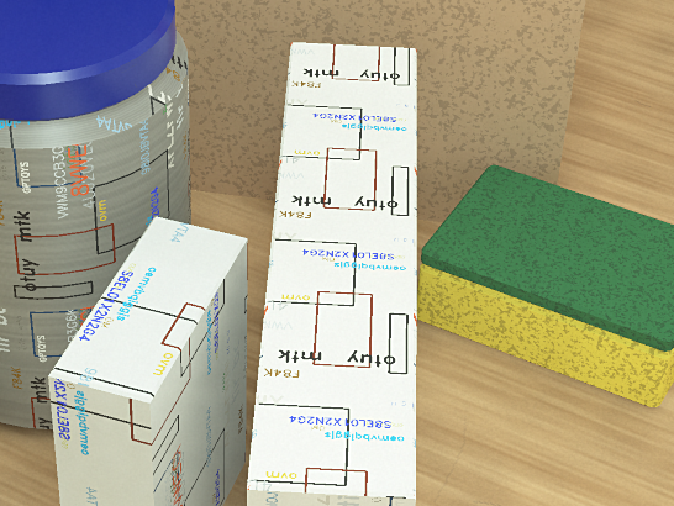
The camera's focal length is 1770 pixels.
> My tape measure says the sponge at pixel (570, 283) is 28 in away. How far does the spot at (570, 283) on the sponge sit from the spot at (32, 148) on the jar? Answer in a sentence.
It comes to 9.2 in.
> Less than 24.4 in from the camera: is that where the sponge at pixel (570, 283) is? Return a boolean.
False
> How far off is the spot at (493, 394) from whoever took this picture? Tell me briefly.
28.2 in from the camera.
